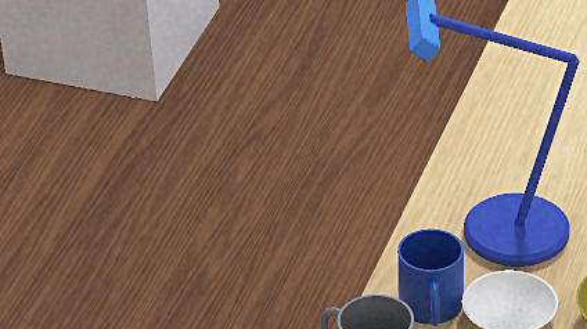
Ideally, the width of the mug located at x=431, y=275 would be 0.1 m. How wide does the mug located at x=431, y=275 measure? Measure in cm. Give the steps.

Distance from the camera ≈ 258.2 cm
Edge pixels: (399, 277), (463, 277)
Apparent span = 463 − 399 = 64 px
Focal length ≈ 2290 px
Actual span = distance from the camera × apparent span ÷ focal length = 258.2 × 64 ÷ 2290 = 7.2 cm
